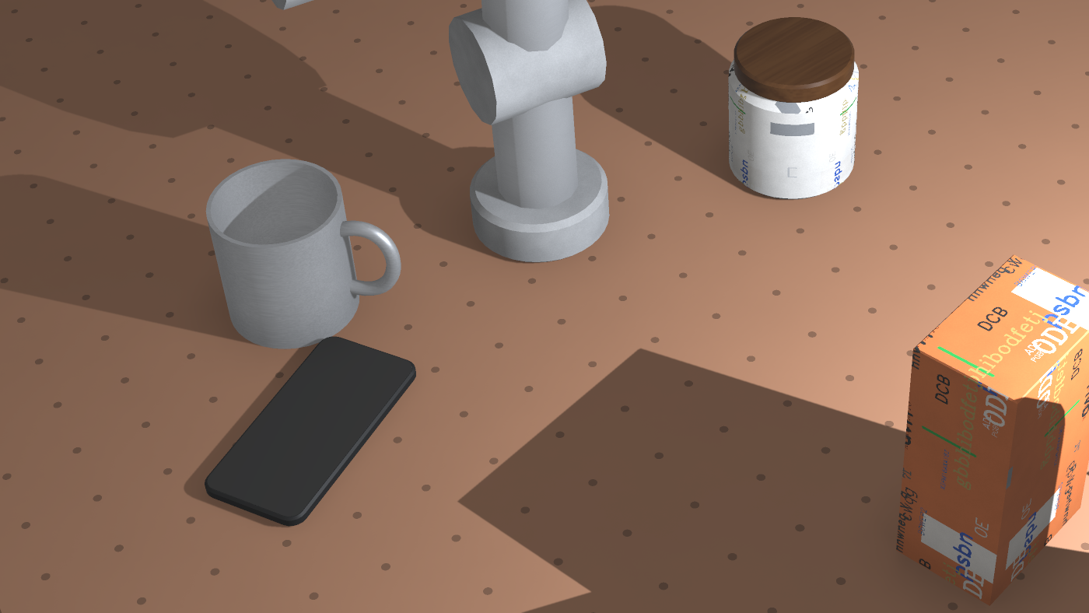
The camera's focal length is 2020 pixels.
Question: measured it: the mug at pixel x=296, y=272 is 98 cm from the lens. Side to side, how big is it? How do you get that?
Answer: Distance ≈ 98.0 cm (from the question)
Edge pixels: (225, 179), (346, 324)
Size in the image = √((346 - 225)² + (324 - 179)²) = 189 px
Actual size = distance · size in the image / focal length = 98.0 · 189 / 2020 = 9.2 cm
